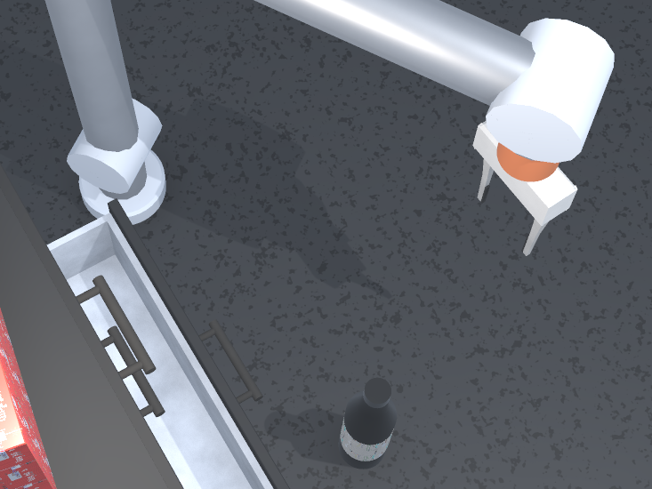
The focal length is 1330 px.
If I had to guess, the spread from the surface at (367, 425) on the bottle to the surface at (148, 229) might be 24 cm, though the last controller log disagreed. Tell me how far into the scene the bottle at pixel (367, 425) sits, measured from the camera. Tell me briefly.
Roughly 152.7 cm.
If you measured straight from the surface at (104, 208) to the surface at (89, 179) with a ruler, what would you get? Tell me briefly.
About 7.2 cm, straight-line.
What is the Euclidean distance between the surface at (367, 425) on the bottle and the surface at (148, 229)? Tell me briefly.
Roughly 44.8 cm.
